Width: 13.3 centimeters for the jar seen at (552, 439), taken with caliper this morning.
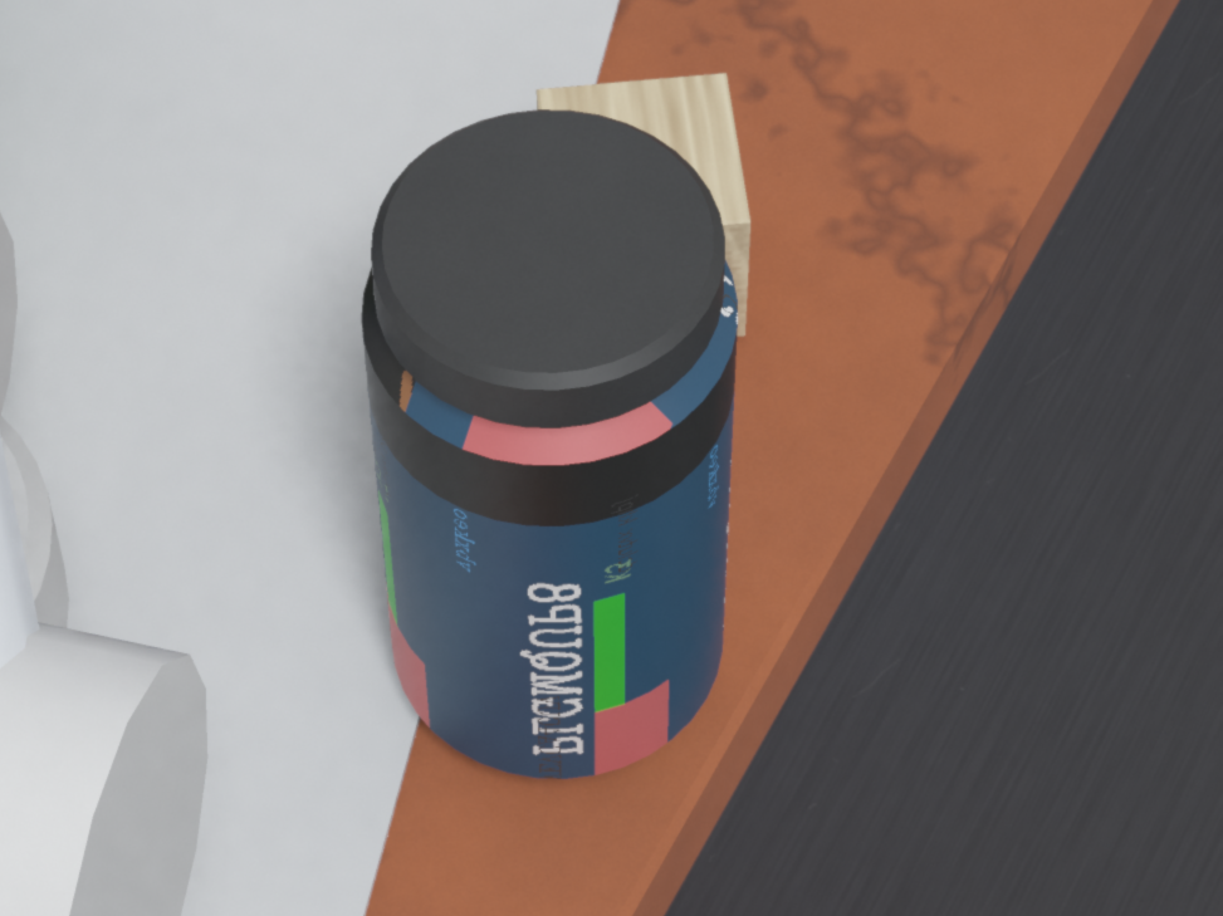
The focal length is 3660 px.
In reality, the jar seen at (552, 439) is 13.3 centimeters wide.
